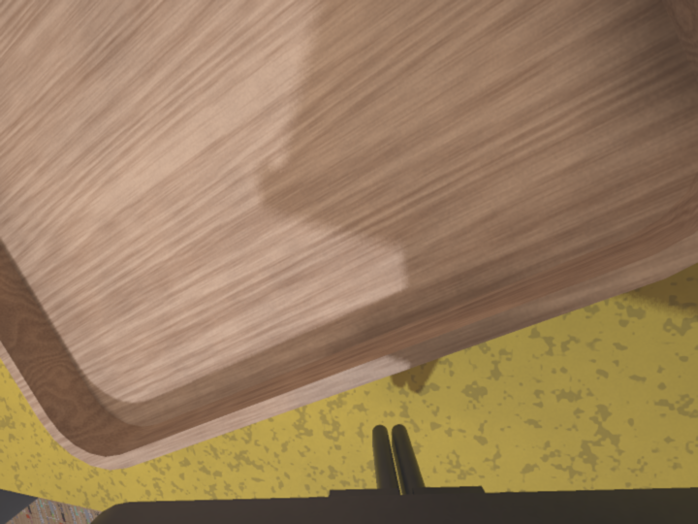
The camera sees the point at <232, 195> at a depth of 14.6 centimetres.
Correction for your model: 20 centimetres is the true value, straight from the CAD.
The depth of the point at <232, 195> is 20 centimetres.
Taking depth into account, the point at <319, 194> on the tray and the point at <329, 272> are 3.5 centimetres apart.
